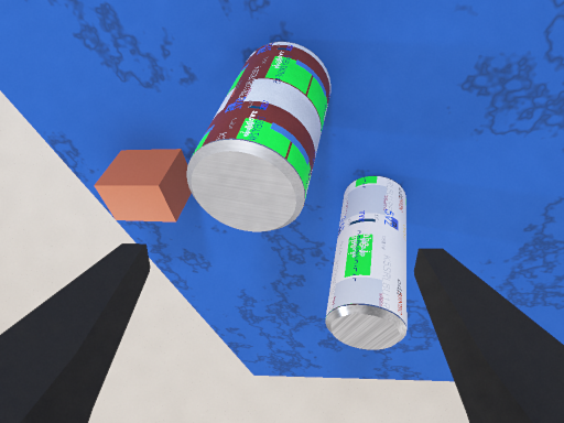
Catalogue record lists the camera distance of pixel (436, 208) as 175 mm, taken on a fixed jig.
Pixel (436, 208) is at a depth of 175 mm.
